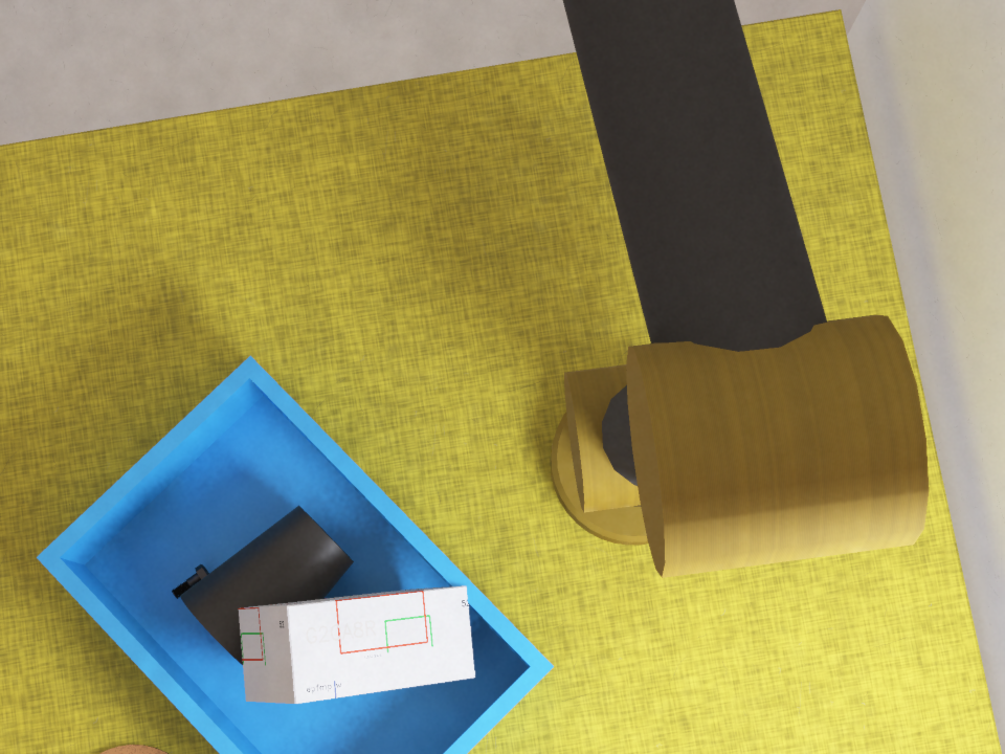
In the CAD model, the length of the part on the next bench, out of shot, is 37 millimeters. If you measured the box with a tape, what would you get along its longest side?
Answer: About 153 millimeters
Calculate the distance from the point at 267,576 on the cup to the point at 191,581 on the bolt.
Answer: About 89 millimeters
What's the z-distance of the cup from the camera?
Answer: About 1175 millimeters
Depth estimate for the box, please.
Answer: About 1123 millimeters
